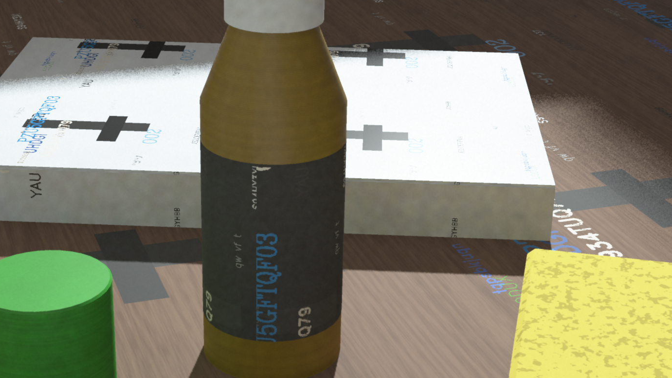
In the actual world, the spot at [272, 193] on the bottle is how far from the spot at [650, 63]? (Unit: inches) about 15.5 inches
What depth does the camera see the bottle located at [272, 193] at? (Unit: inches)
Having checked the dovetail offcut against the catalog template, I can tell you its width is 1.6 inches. about 15.9 inches
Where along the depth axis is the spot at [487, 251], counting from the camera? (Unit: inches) about 20.6 inches
